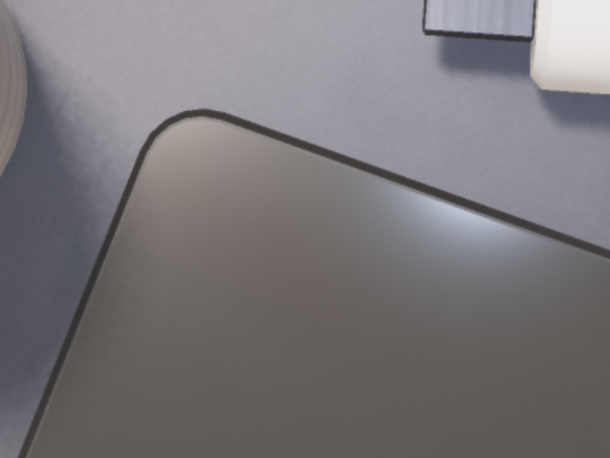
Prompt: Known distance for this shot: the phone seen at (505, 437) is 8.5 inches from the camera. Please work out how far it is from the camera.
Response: 8.5 inches

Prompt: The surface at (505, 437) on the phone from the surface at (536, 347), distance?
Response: 0.5 inches

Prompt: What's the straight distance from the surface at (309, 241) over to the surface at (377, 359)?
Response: 0.8 inches

